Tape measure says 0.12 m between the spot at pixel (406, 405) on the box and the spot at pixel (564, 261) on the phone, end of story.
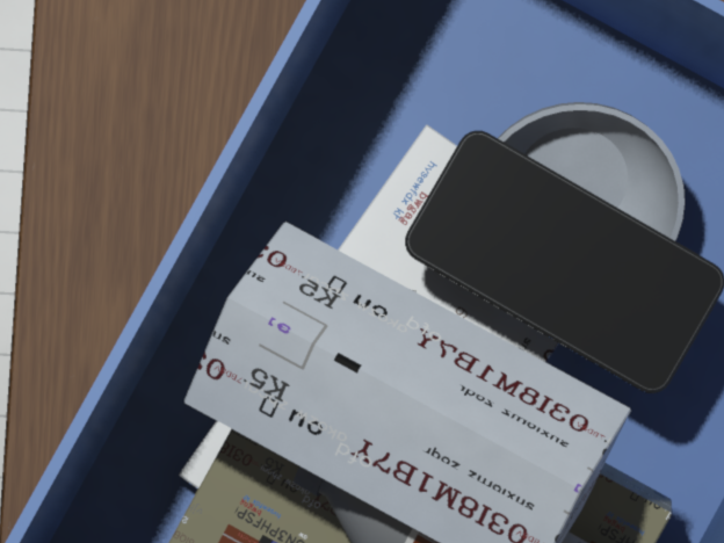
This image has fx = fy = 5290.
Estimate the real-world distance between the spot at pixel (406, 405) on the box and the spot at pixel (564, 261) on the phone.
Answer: From what you told me, 0.12 m.
